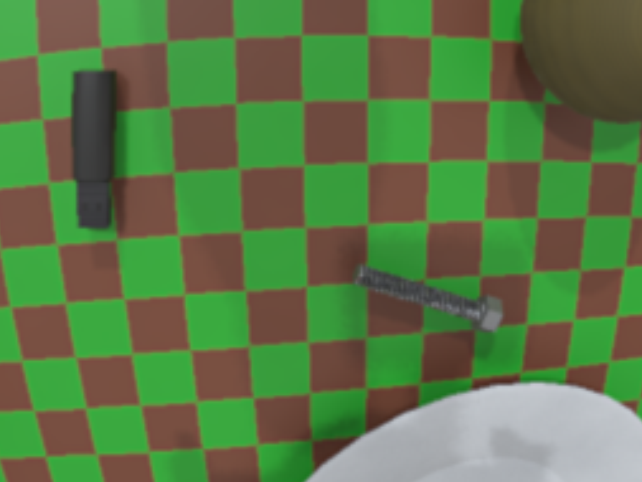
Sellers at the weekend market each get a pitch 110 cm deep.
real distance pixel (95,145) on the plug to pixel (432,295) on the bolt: 10 cm.
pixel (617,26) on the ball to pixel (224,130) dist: 10 cm.
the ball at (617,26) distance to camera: 12 cm.
